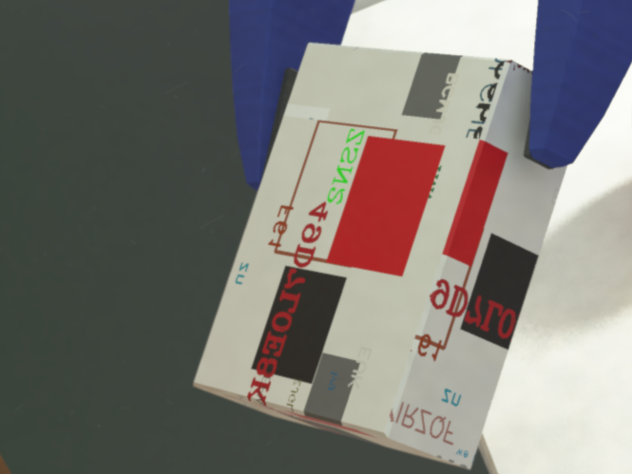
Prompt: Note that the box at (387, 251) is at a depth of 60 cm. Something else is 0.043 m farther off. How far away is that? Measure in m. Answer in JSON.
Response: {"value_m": 0.643}

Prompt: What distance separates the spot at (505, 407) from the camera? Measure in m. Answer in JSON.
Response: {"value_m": 1.192}

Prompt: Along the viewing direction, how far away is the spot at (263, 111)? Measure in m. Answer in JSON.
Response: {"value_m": 0.665}

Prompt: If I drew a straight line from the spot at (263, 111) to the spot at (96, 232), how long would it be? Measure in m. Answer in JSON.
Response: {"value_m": 2.825}

